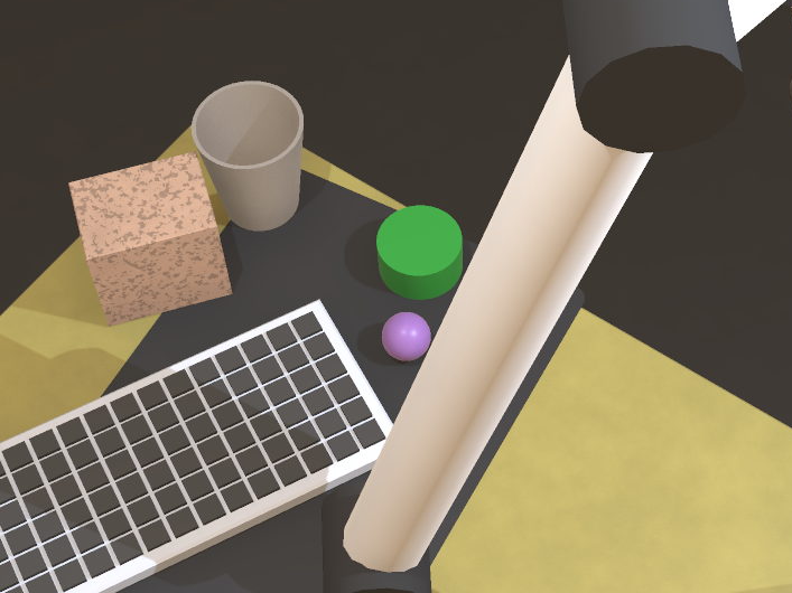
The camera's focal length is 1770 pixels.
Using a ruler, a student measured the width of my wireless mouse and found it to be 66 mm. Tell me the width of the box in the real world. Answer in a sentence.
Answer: The span of the box from edge to edge is 87 mm.
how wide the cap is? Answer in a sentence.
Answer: In reality, the cap is 58 mm wide.
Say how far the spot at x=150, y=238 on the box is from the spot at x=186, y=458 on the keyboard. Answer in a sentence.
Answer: Between the spot at x=150, y=238 on the box and the spot at x=186, y=458 on the keyboard, the distance is 146 mm.
